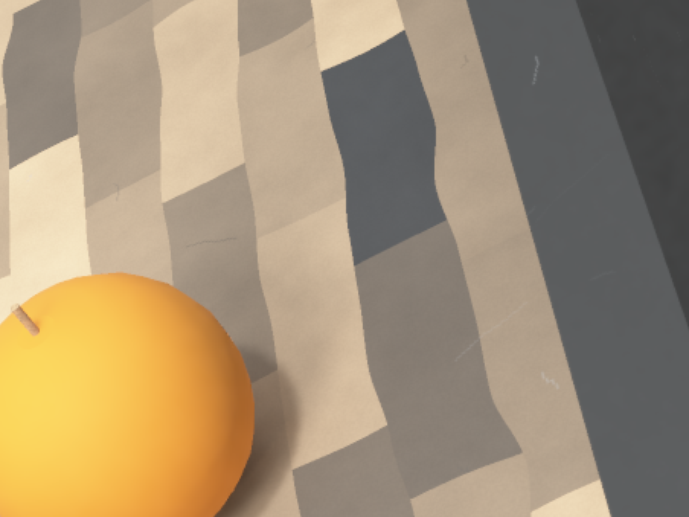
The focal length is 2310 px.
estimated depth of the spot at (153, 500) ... 59 cm
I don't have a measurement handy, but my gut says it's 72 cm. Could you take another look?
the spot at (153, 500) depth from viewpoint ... 59 cm
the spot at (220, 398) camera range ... 59 cm
